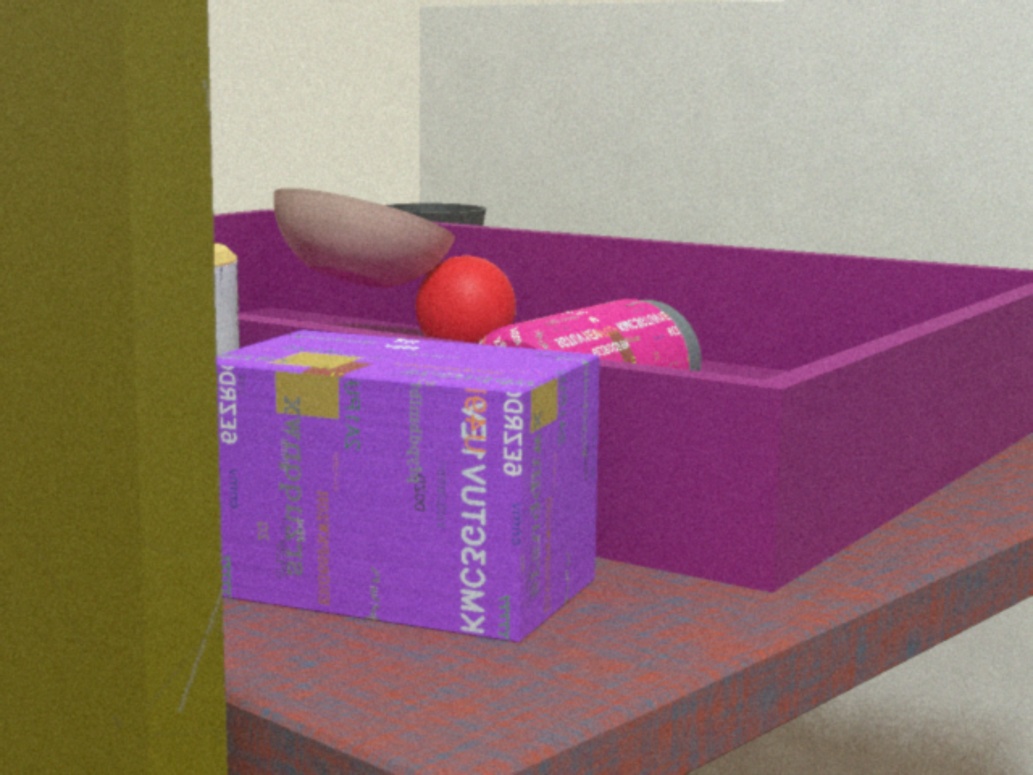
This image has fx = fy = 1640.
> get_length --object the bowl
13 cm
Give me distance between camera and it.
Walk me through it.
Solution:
True span = 13.0 cm (as stated)
Opposite edges: (276, 220), (438, 261)
Span in pixels = √((438 − 276)² + (261 − 220)²) = 167 px
Depth = focal length × true span / span in pixels = 1640 × 13.0 / 167 = 127.7 cm
